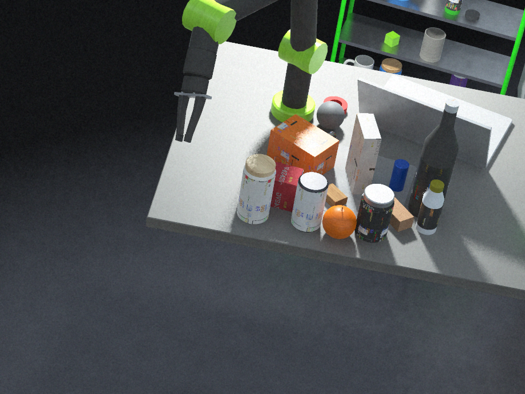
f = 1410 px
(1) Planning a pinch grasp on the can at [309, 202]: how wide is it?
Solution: 7 centimeters.
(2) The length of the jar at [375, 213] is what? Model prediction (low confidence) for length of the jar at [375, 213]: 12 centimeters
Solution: 13 centimeters.
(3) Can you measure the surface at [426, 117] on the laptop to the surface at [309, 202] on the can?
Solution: 39 centimeters.
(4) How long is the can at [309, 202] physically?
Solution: 13 centimeters.
